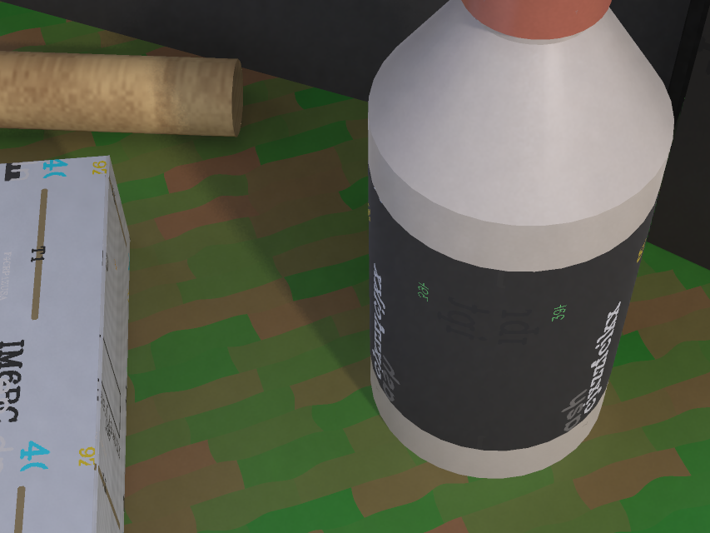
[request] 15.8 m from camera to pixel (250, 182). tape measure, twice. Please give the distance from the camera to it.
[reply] Roughly 15.8 inches. The 15.8 m figure must have the wrong number or unit.
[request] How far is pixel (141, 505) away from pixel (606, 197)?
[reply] 6 inches
